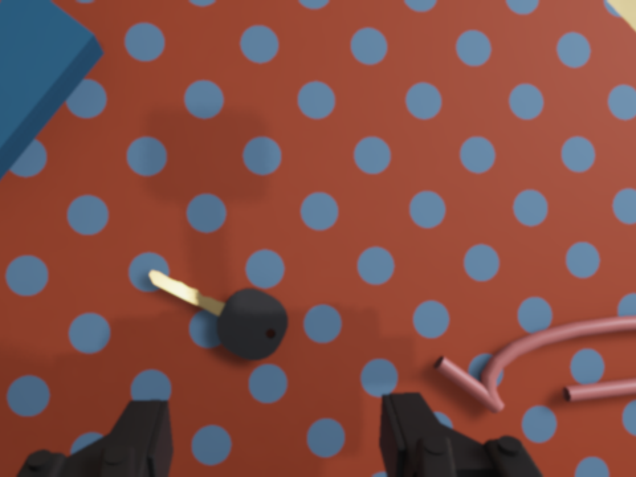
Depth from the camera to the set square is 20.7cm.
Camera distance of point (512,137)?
Roughly 26cm.
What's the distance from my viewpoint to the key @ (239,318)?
Close to 23.3cm.
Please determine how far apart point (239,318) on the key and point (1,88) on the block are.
My estimate is 12.3cm.
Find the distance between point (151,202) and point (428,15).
approx 14.3cm
